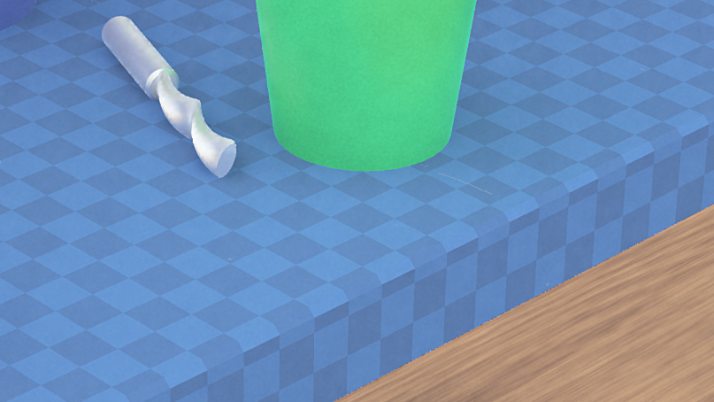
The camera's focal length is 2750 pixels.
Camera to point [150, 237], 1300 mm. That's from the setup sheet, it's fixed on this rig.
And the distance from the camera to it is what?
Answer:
Measured from the camera, point [150, 237] is 1300 mm away.
